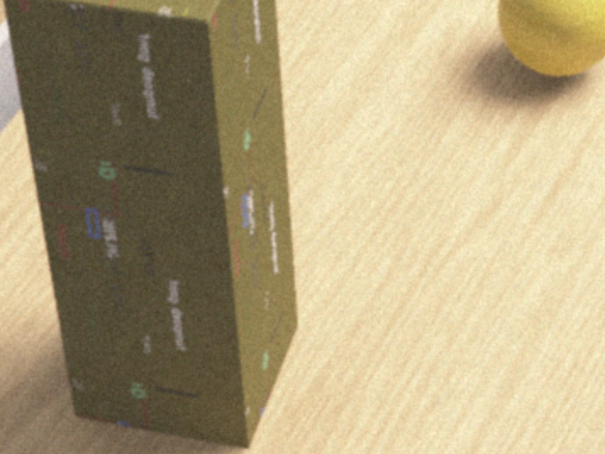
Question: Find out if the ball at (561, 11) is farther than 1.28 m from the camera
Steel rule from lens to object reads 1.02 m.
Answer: Nope

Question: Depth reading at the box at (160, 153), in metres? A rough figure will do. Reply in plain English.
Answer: The range from the camera to the box at (160, 153) is 0.81 m.

